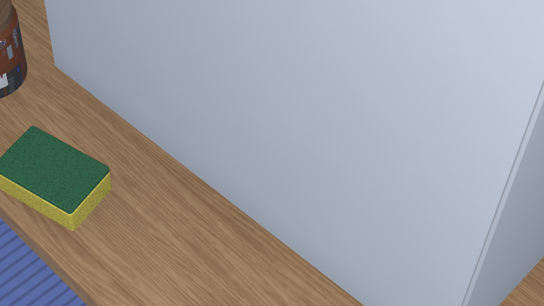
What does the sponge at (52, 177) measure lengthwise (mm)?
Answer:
104 mm
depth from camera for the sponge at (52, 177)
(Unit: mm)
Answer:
1032 mm
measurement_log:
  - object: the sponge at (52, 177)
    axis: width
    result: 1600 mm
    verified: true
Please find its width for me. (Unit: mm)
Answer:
About 70 mm, going by the photo. Is 1600 mm a typo?
